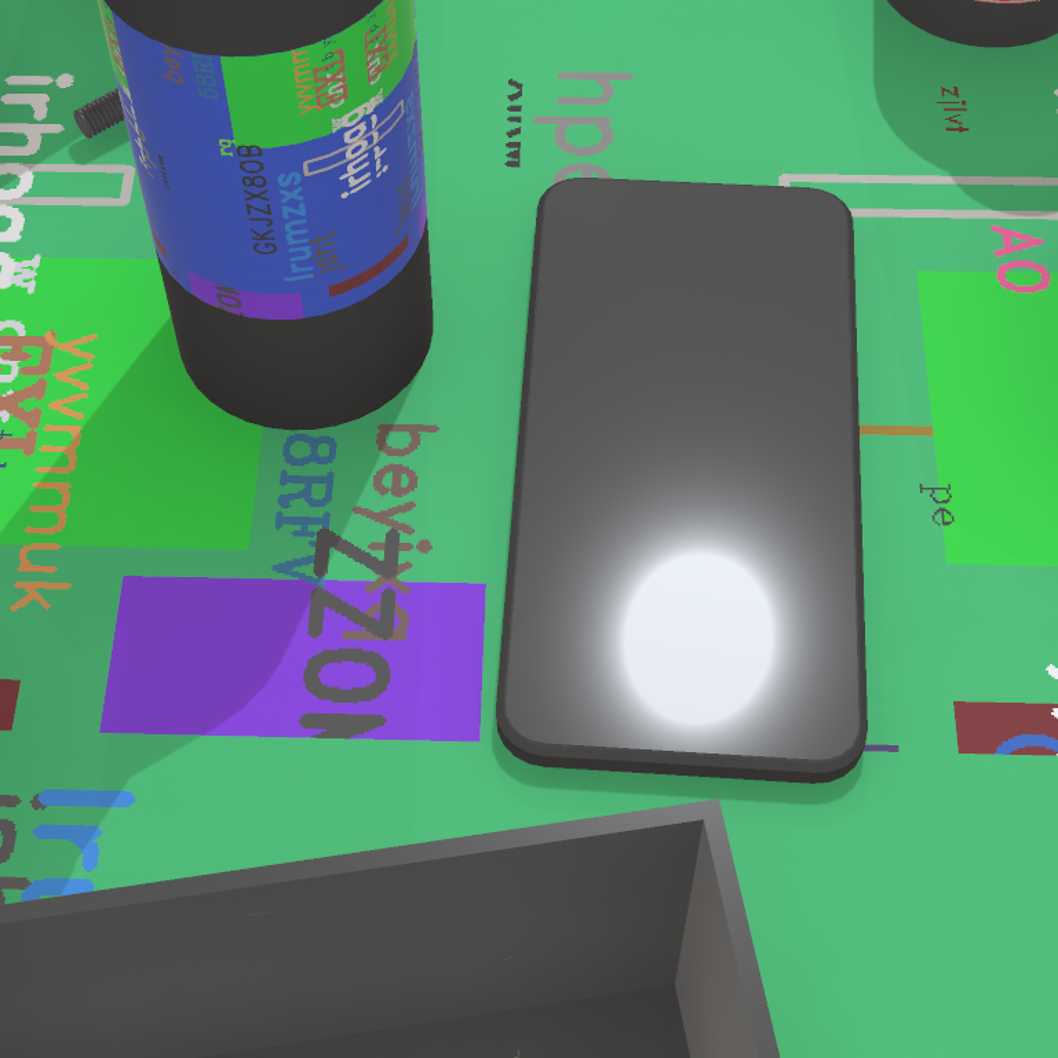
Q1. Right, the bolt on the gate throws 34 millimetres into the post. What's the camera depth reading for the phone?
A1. Roughly 441 millimetres.

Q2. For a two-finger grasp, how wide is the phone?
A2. Roughly 74 millimetres.

